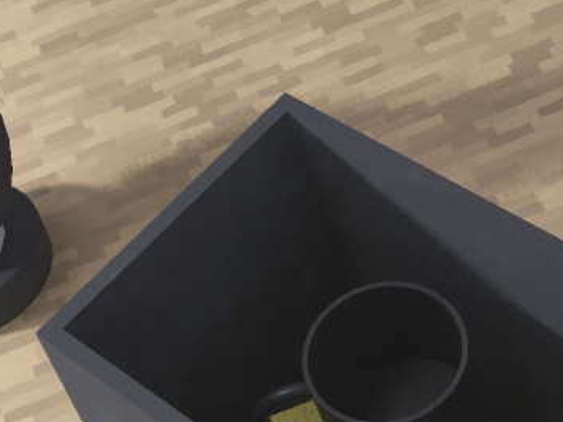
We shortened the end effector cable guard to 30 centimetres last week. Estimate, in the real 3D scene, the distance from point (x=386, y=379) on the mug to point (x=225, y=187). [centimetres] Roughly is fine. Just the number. 15
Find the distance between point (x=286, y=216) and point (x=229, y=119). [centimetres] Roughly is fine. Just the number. 28
